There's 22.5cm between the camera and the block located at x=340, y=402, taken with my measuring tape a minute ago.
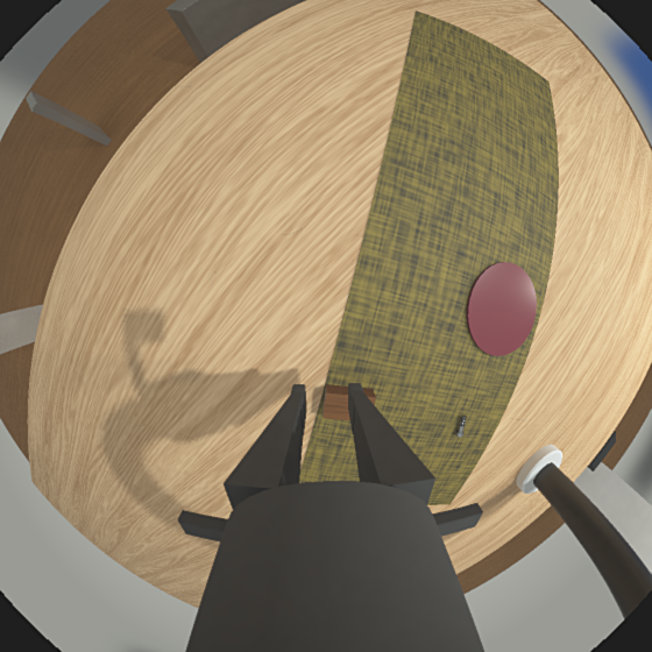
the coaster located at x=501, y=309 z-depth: 22.4cm
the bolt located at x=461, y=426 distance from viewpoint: 24.8cm
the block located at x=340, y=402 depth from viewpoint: 22.5cm
